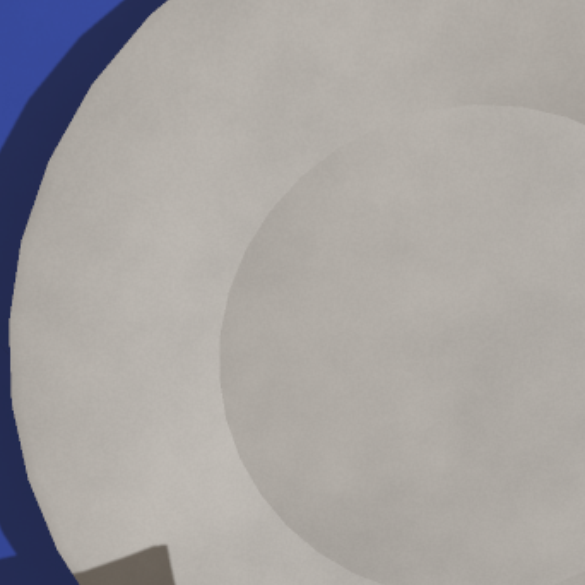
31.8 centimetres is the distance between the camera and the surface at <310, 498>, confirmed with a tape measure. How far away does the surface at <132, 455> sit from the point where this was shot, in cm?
30.5
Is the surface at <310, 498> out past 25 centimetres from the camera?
yes
